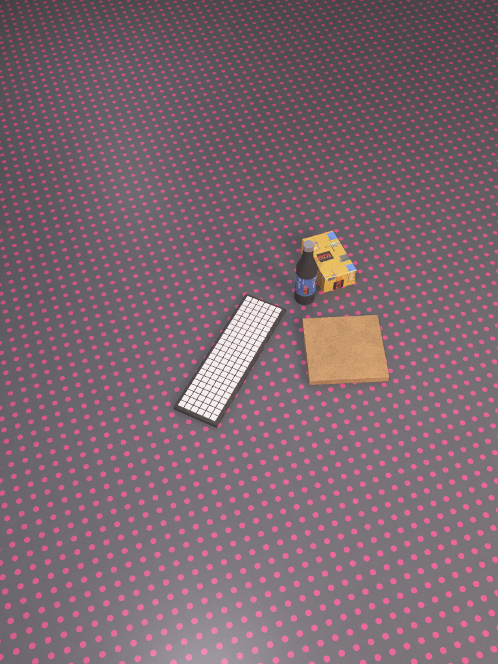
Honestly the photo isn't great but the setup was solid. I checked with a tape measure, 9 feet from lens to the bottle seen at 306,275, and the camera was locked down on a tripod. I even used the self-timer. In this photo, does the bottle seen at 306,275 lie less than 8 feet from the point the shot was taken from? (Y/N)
N
